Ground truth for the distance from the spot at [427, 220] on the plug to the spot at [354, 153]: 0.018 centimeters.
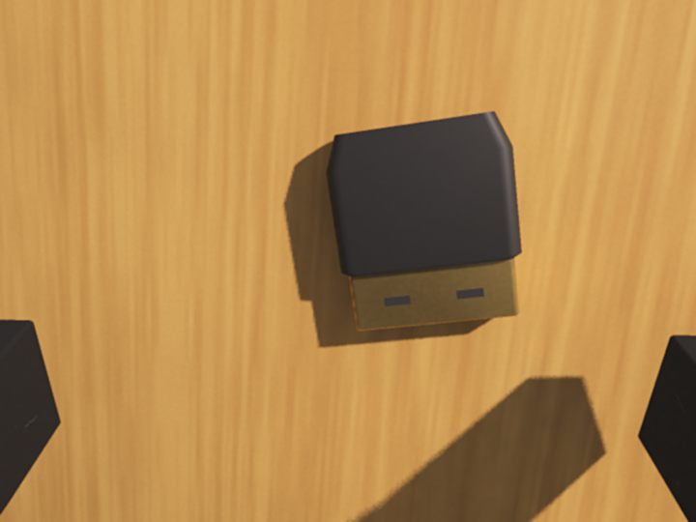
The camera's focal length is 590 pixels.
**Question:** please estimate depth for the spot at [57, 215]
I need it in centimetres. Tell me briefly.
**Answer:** Its depth is about 11.5 centimeters.

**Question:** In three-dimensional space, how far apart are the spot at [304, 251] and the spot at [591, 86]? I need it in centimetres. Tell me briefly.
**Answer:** Roughly 5.7 centimeters.

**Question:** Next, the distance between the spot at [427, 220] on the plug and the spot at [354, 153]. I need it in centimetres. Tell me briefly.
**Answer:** About 1.7 centimeters, going by the photo. Is 0.018 centimeters a typo?

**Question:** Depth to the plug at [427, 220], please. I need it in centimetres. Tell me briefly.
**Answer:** Approximately 9.8 centimeters.

